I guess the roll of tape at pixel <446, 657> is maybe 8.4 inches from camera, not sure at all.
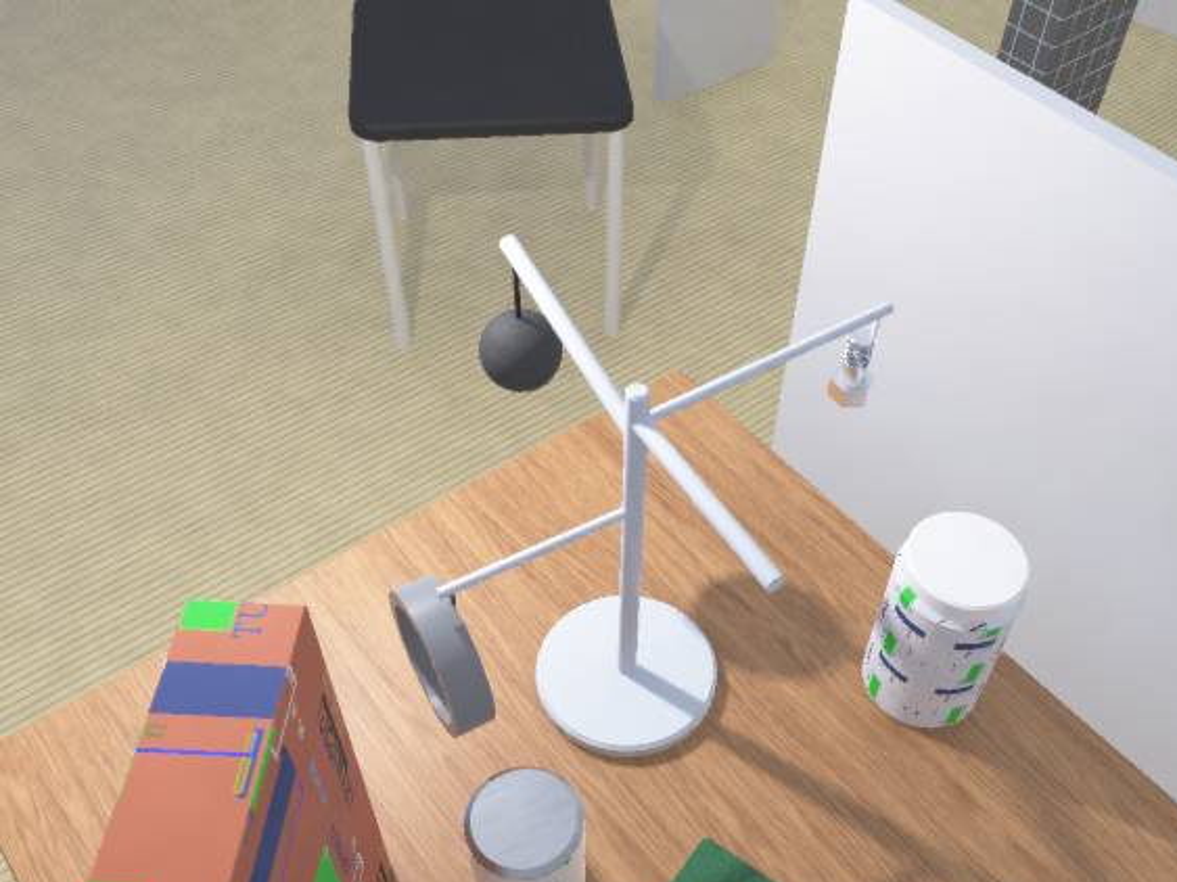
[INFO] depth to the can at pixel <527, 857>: 24.8 inches
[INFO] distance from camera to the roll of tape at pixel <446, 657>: 25.6 inches
